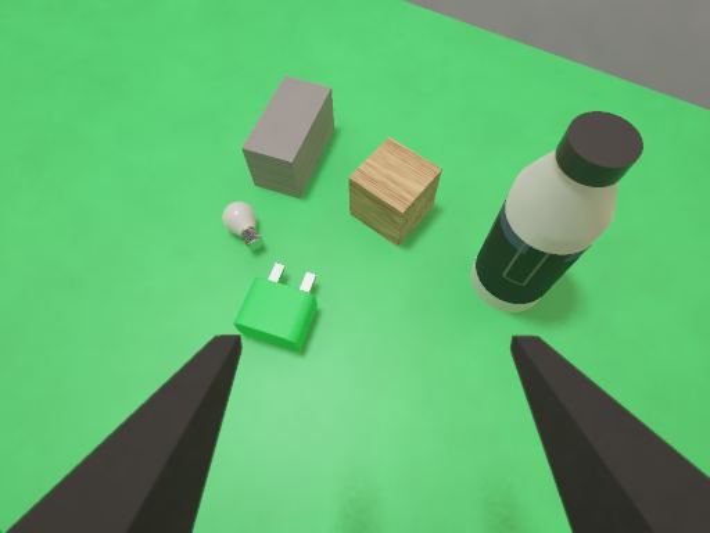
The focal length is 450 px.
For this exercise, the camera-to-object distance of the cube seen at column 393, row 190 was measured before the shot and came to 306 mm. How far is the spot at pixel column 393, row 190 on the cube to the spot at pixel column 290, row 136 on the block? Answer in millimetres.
89
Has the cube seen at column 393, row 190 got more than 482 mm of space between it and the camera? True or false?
False.
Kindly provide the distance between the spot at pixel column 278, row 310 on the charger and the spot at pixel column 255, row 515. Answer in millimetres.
121
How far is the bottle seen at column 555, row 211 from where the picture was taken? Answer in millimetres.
217
